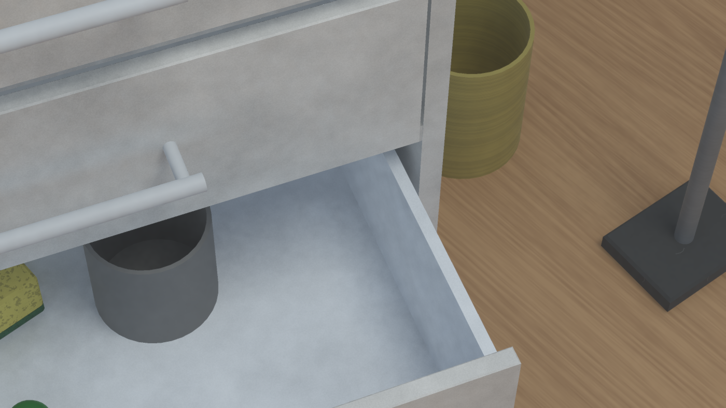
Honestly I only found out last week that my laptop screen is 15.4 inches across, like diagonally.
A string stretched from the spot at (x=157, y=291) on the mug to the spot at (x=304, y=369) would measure 4.4 inches.
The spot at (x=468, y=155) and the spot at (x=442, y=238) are 2.4 inches apart.
